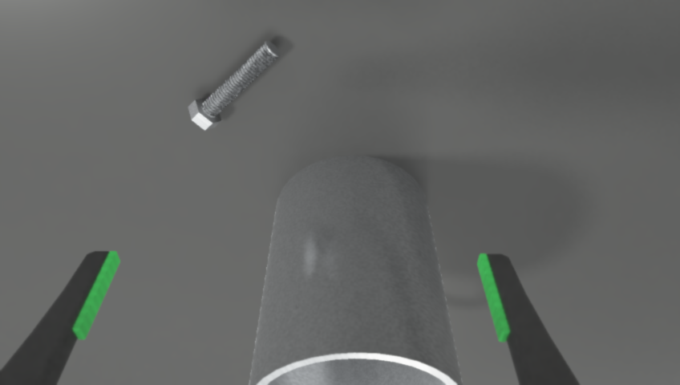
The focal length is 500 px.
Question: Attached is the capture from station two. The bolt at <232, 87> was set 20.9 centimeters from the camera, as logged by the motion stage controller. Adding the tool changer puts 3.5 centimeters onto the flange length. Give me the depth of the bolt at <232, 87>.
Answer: 20.9 centimeters

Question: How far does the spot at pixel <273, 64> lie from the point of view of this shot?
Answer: Roughly 21.3 centimeters

